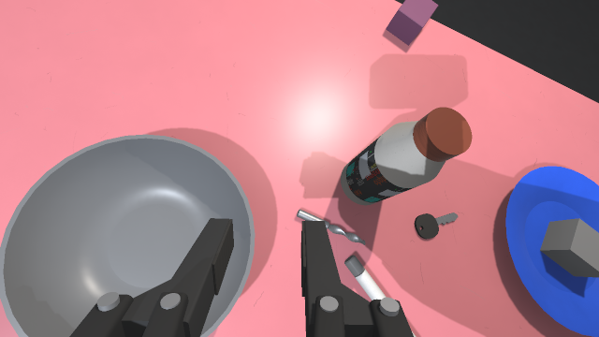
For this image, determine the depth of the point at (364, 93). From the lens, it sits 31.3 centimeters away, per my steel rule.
The point at (364, 93) is at a depth of 31.3 centimeters.
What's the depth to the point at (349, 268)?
The z-distance from the camera to the point at (349, 268) is 24.8 centimeters.
